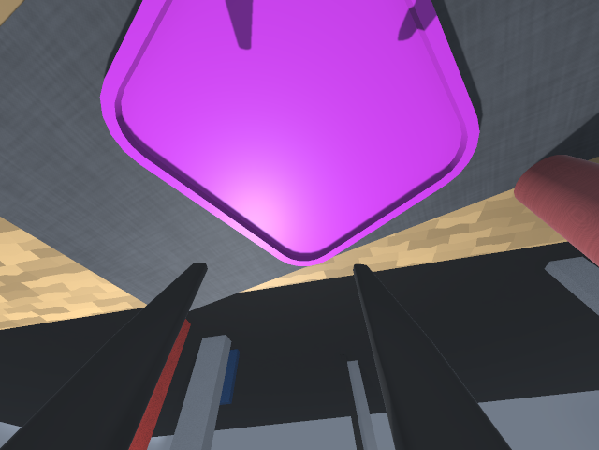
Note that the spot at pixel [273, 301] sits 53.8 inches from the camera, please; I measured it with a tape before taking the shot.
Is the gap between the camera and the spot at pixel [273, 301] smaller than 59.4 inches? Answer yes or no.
yes

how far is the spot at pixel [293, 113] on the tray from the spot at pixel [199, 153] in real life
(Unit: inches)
2.6 inches

